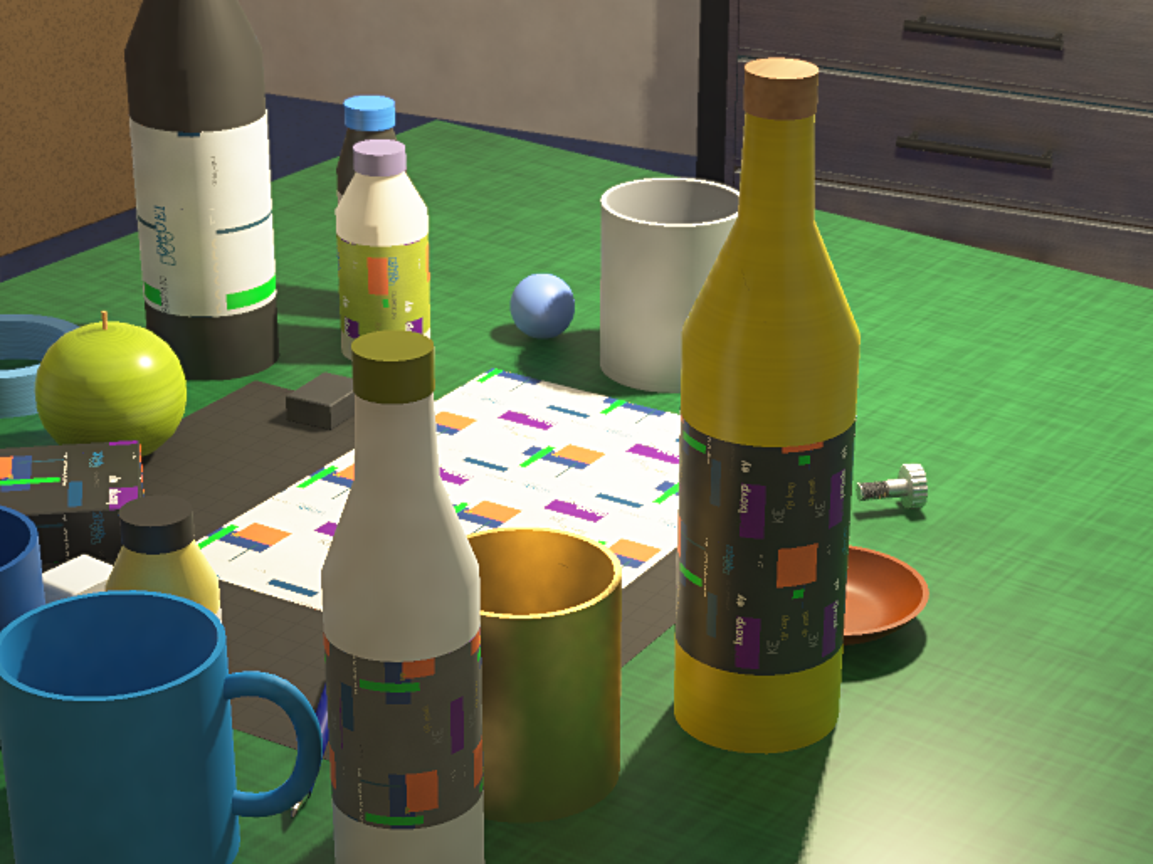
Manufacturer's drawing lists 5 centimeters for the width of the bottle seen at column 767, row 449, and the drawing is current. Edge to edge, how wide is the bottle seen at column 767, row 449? 5 centimeters
